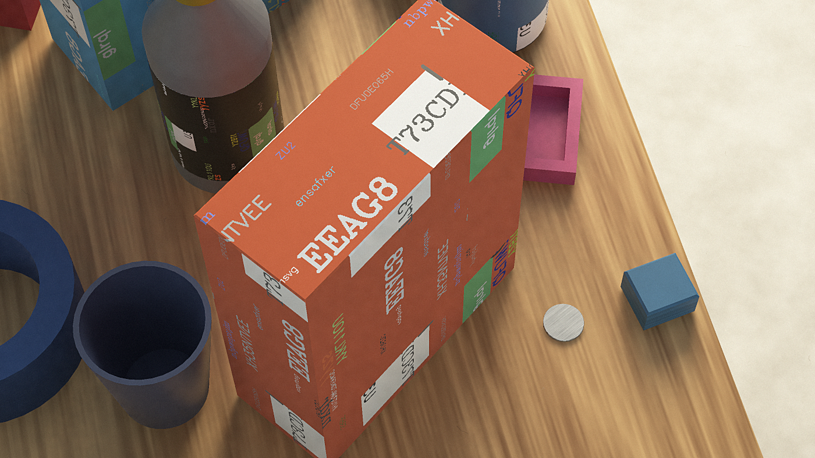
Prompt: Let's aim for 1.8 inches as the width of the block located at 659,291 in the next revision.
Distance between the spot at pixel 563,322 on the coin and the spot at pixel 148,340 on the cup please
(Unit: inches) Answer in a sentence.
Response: The segment joining the spot at pixel 563,322 on the coin and the spot at pixel 148,340 on the cup has a length of 8.8 inches.

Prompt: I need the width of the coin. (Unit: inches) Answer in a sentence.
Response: The physical width of the coin comes out to 0.9 inches.

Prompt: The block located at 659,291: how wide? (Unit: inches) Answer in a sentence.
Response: The width of the block located at 659,291 is 1.4 inches.

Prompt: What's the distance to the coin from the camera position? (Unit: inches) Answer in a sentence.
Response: The coin sits 35.9 inches from the camera.

